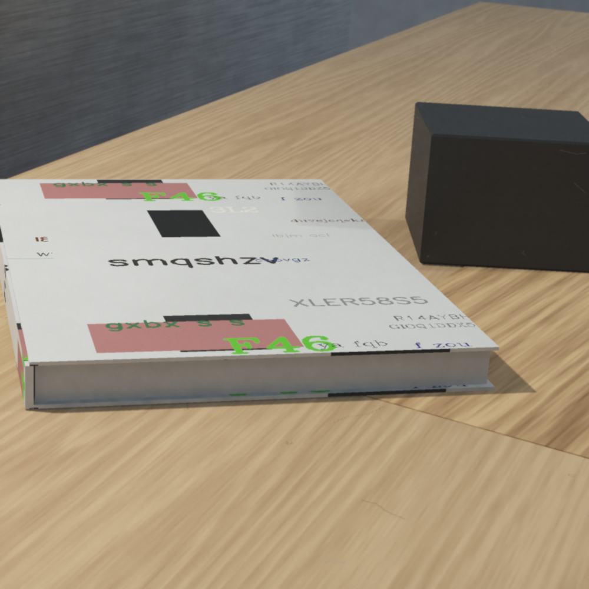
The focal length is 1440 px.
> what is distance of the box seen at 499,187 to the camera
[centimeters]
~47.4 cm
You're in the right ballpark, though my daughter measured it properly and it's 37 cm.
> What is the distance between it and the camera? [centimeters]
37 cm
